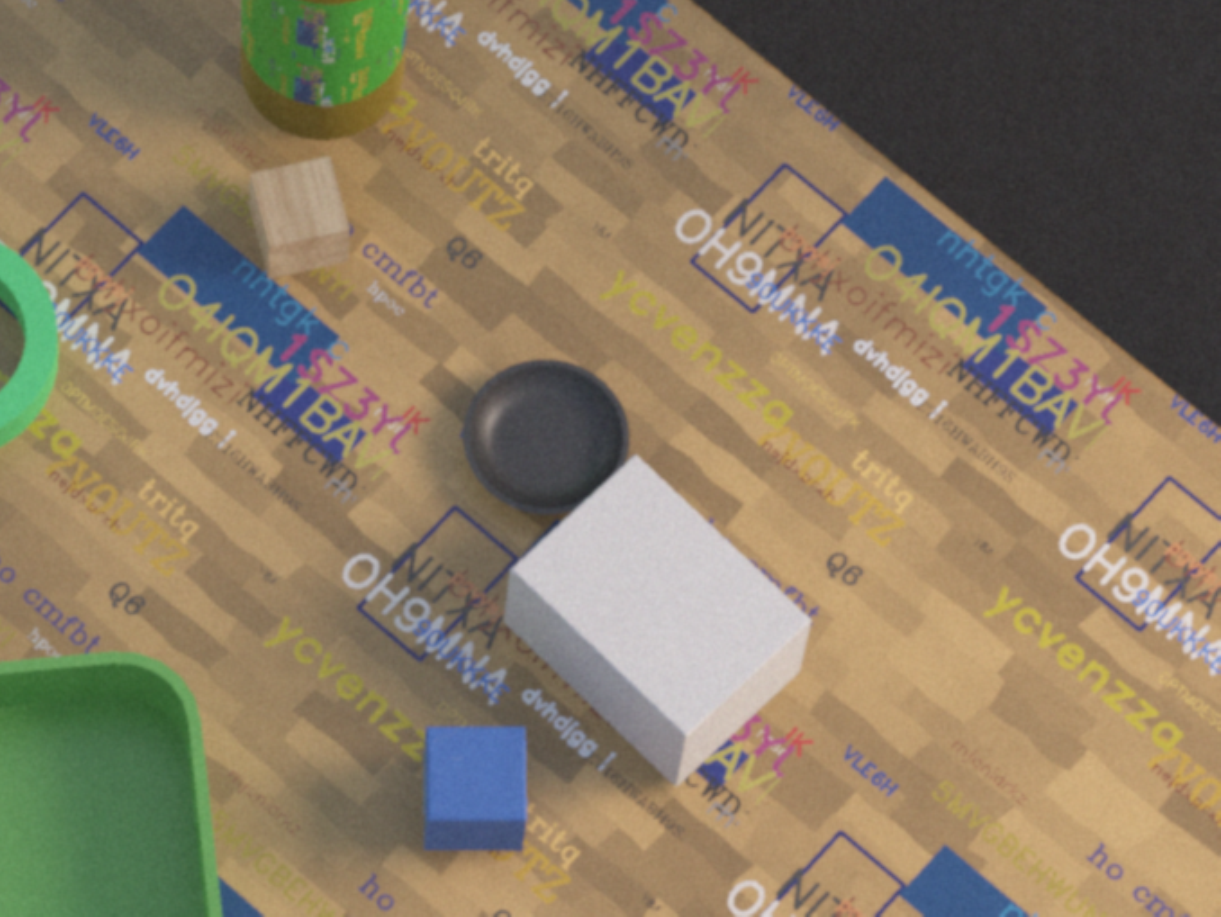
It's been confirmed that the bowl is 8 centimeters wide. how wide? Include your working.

Physical size ≈ 8.0 cm (as stated)
So the width is 8.0 cm.
